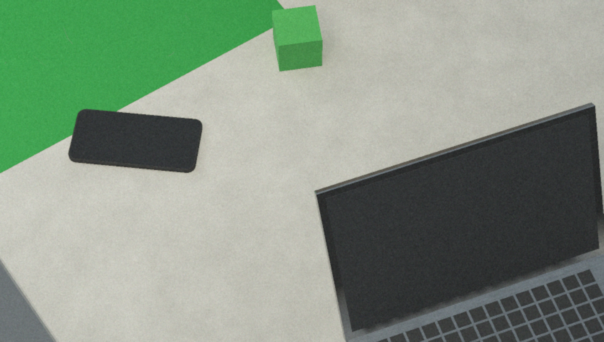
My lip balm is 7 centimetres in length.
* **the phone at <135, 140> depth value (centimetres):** 170
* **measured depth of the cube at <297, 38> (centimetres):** 172
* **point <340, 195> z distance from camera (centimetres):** 147
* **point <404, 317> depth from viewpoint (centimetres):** 157
